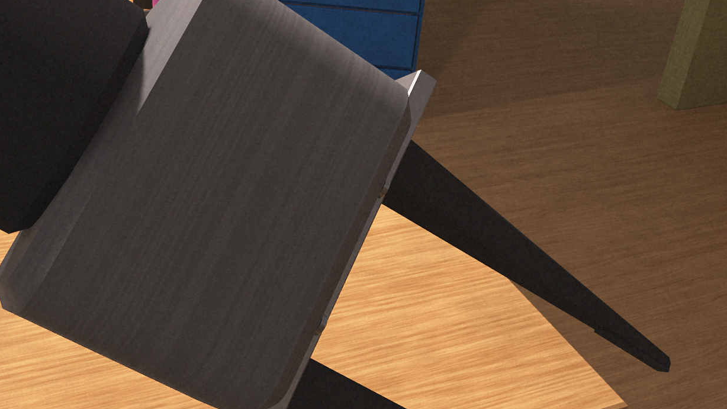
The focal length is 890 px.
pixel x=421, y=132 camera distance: 2.66 m.
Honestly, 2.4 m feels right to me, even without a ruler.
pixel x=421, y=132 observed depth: 2.66 m.
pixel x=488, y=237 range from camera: 0.23 m.
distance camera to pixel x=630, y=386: 1.79 m.
